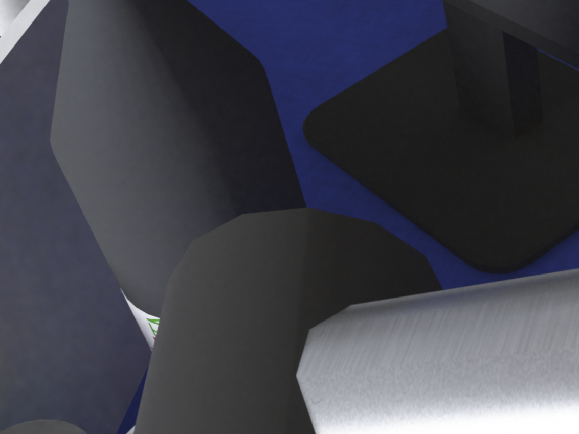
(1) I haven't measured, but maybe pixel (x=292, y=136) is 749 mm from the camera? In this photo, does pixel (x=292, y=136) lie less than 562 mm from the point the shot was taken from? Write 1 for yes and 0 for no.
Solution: 0
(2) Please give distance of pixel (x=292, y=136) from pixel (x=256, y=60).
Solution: 350 mm
